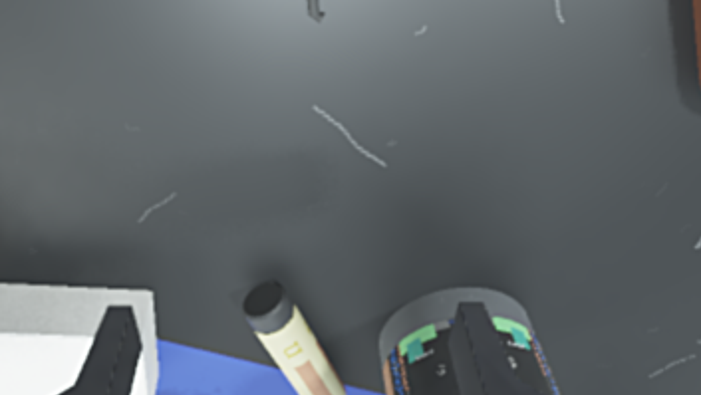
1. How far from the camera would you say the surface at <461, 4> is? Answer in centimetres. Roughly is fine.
17
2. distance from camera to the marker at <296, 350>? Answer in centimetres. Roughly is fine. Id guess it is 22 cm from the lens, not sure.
23
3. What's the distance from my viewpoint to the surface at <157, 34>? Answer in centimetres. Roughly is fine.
17
